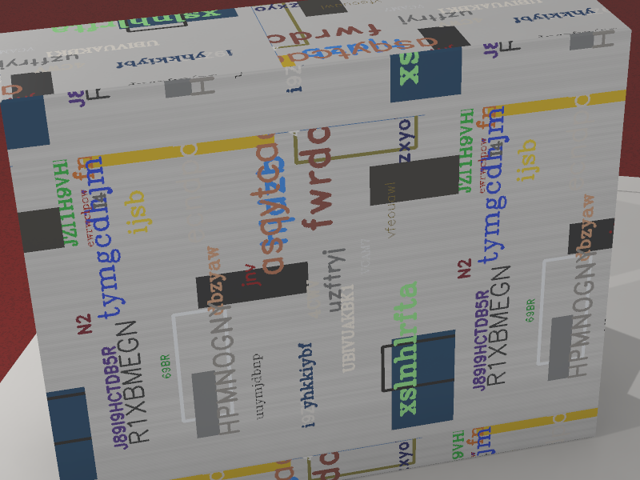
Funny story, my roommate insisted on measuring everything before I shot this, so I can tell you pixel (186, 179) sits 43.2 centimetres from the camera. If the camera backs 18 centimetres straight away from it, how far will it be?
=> 61.2 centimetres
